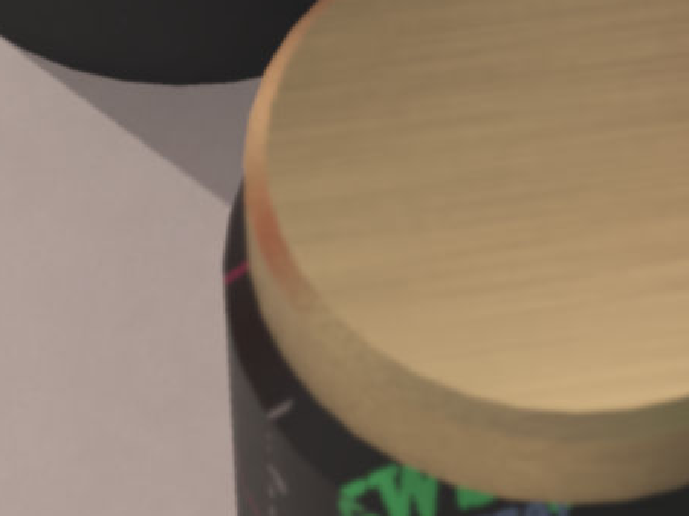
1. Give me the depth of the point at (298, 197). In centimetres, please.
I'd estimate 25.7 centimetres.
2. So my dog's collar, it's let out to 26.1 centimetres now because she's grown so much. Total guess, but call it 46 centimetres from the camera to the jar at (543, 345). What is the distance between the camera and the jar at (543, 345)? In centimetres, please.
Looks like 24.8 centimetres.
